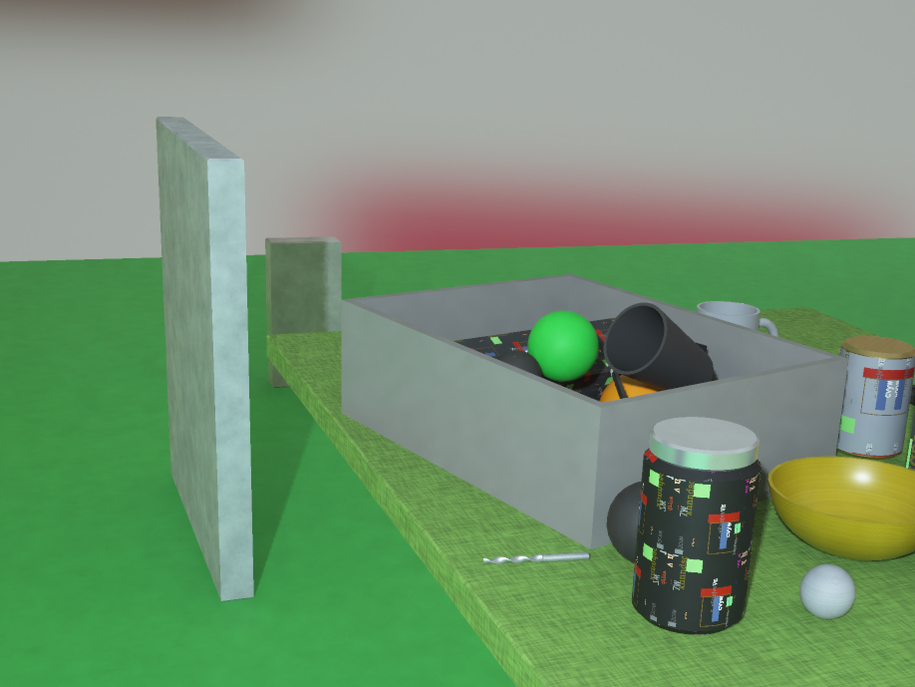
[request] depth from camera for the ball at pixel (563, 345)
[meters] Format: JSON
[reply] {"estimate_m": 1.157}
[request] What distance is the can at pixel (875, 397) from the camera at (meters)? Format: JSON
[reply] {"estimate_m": 1.239}
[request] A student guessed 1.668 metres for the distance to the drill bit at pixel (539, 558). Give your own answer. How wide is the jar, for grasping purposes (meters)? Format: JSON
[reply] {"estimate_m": 0.079}
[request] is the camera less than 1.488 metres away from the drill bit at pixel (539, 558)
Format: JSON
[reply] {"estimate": true}
